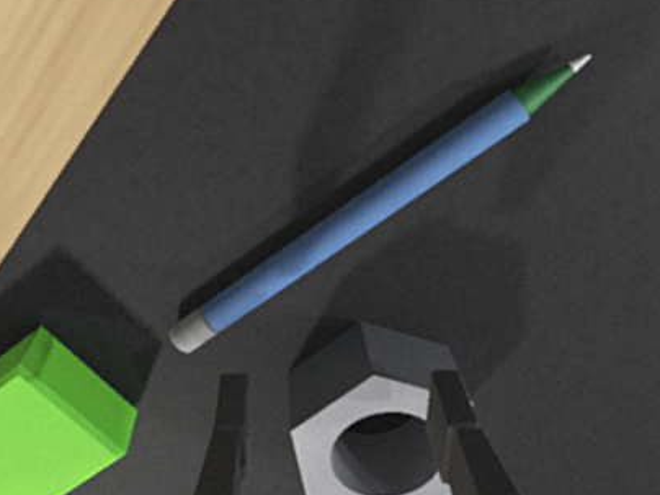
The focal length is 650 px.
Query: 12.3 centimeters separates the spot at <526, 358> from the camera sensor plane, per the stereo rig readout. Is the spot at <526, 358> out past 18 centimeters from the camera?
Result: No.
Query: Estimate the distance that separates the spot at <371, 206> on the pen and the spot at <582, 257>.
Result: 3.9 centimeters.
